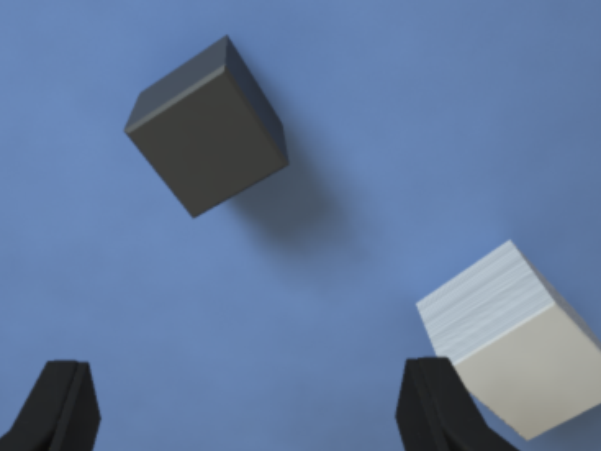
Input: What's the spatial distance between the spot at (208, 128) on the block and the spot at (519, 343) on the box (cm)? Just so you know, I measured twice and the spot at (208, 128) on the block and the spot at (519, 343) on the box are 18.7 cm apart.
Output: 18.7
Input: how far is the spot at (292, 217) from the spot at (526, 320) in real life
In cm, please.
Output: 12.6
